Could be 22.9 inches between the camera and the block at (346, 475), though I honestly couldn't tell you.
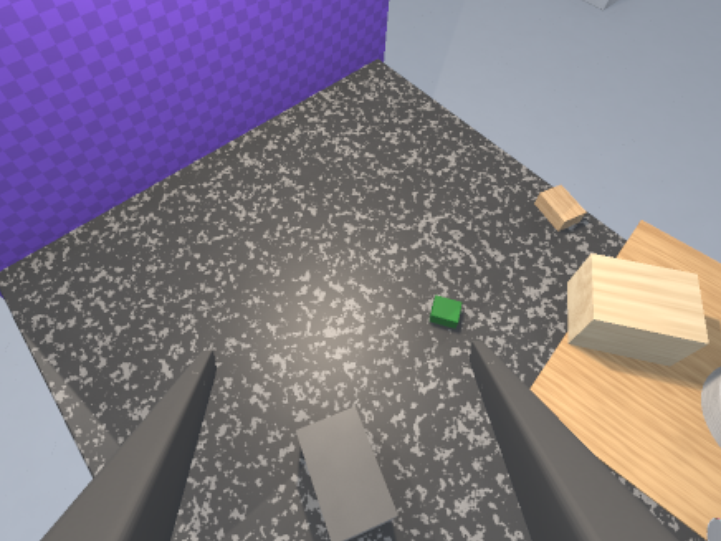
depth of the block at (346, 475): 13.7 inches
